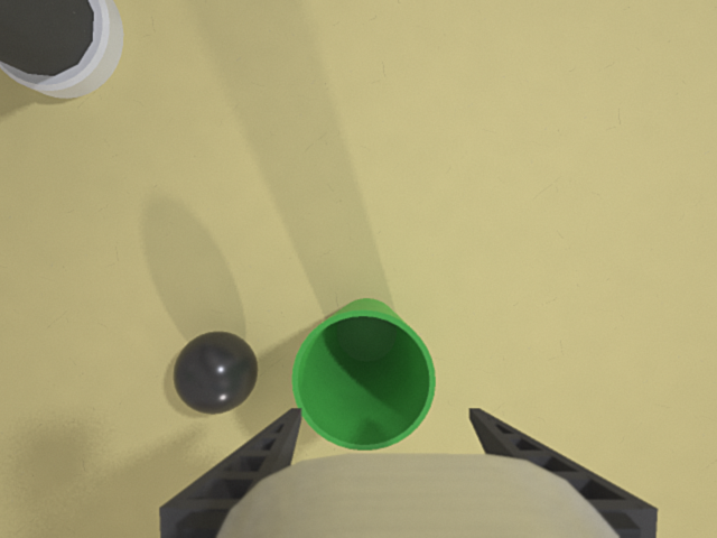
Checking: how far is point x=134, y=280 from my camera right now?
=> approximately 33.2 cm
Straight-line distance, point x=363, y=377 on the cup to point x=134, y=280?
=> approximately 18.8 cm
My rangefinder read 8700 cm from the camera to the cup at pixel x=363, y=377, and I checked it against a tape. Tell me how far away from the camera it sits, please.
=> That 8700 cm doesn't fit this picture. I'd estimate 29.9 cm.
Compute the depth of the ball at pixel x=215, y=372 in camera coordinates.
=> approximately 27.9 cm
